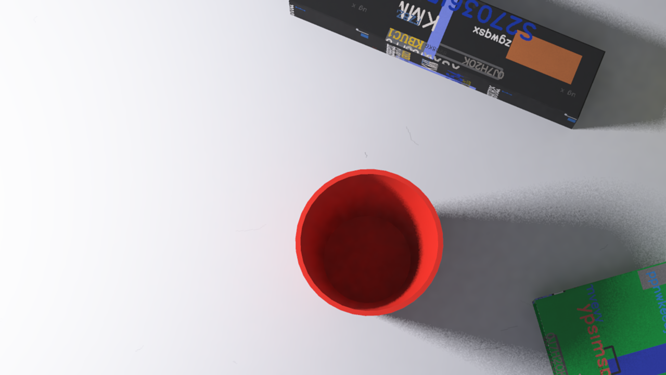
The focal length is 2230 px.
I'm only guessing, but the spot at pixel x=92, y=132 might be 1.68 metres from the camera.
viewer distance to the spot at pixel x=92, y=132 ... 1.42 metres
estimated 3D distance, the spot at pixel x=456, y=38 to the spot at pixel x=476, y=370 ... 0.21 metres
